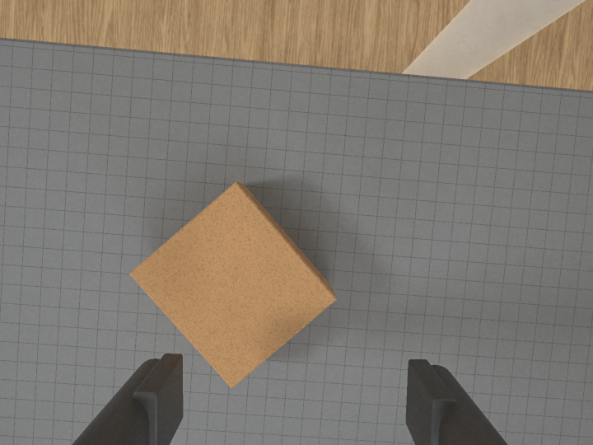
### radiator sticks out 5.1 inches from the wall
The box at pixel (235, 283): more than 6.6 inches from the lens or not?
Yes.

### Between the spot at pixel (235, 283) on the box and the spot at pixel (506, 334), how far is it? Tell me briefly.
Around 5.9 inches, point to point.

